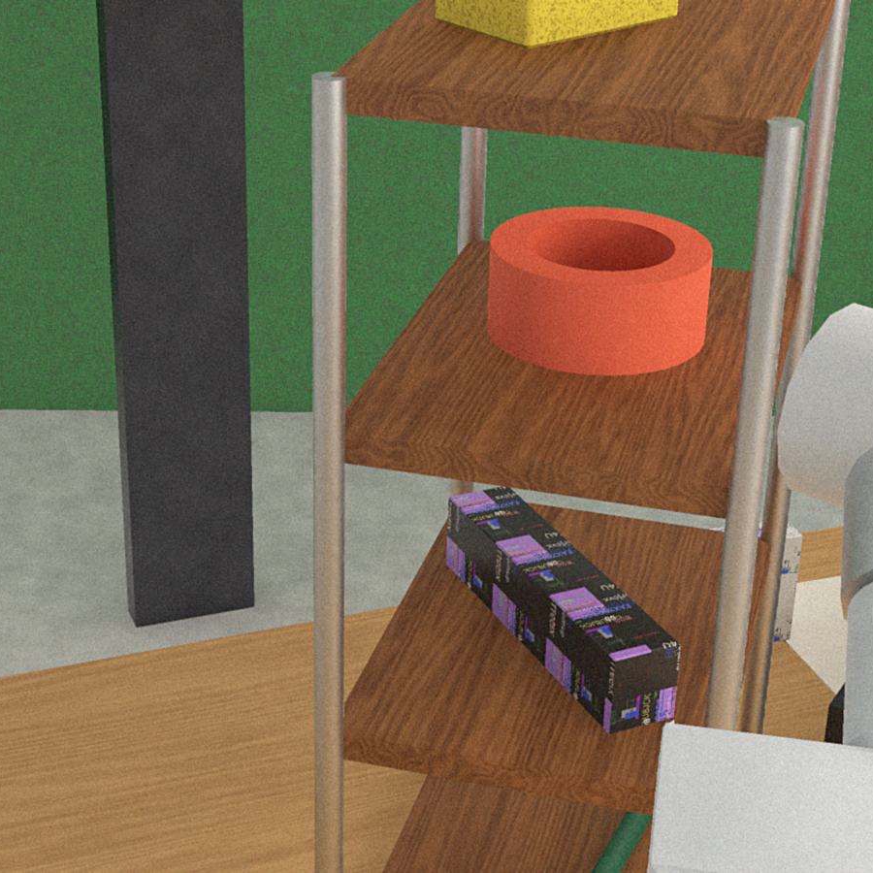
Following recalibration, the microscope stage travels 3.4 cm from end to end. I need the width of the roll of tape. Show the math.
Depth ~ 97.9 cm
Edges: (489, 285), (708, 297)
Size in the image = sqrt((708 - 489)**2 + (297 - 285)**2) = 219 px
Focal length ~ 1940 px
Actual size = depth * size in the image / focal length = 97.9 * 219 / 1940 = 11.1 cm
